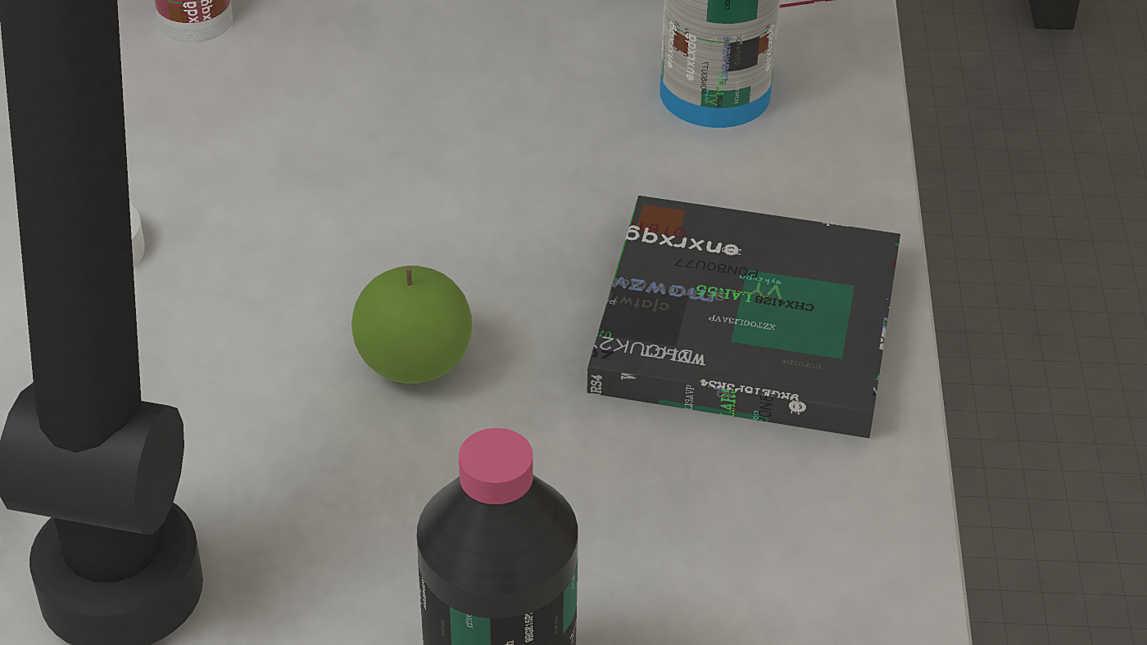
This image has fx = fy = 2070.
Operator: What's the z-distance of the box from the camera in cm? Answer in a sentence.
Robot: Along the camera's viewing axis, the box is 108.8cm out.
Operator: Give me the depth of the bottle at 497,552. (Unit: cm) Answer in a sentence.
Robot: The bottle at 497,552 sits 83.8cm from the camera.
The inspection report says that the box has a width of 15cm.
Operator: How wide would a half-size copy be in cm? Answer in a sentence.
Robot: That would be 7.5cm.
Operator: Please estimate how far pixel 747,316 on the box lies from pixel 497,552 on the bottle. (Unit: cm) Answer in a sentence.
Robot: Measured point to point, pixel 747,316 on the box and pixel 497,552 on the bottle are 30.2cm apart.
